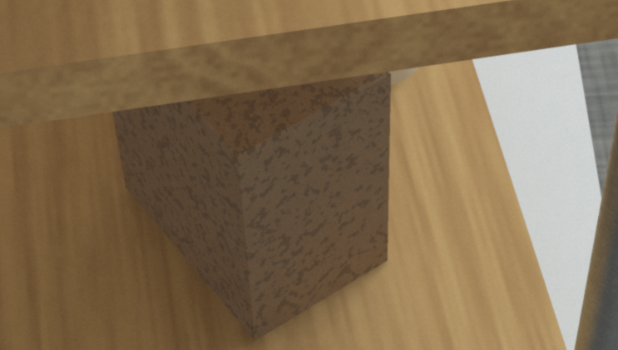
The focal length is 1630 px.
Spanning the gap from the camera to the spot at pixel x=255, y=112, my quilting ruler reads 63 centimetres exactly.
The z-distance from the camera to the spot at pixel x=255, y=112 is 63 centimetres.
